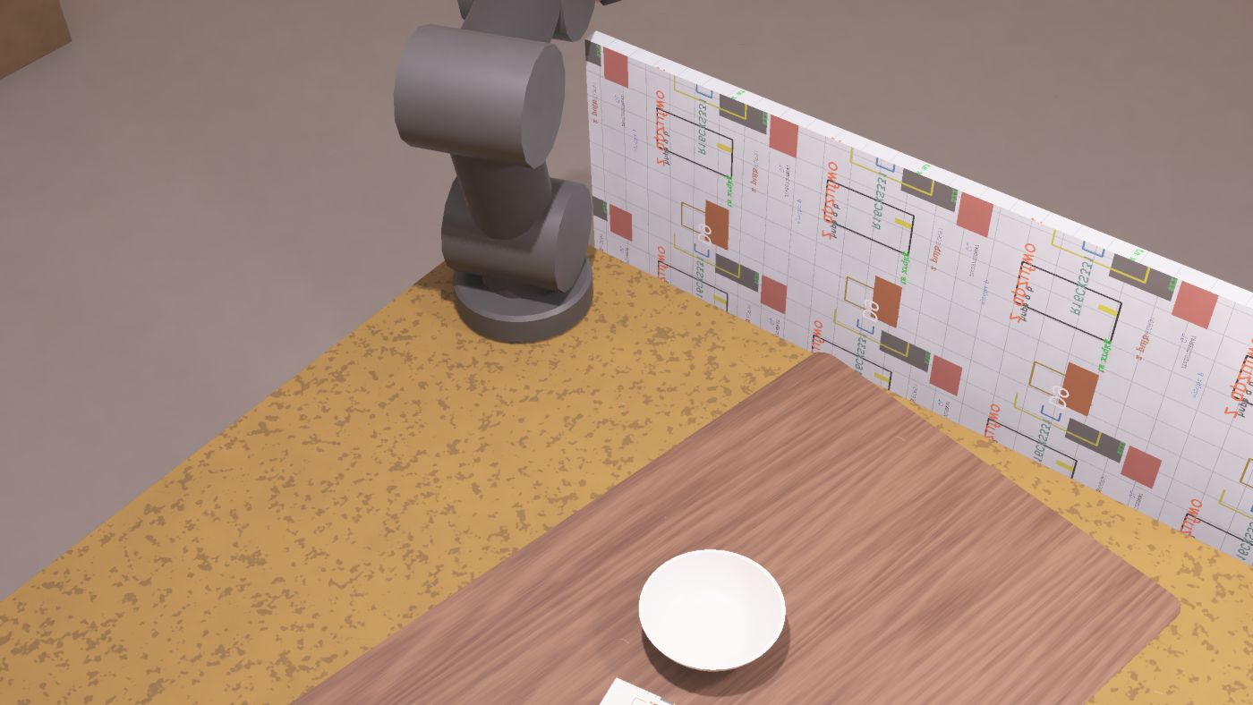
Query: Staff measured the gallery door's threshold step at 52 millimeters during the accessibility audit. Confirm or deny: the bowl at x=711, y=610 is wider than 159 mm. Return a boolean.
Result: false
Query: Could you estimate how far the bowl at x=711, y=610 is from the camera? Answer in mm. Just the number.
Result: 1191
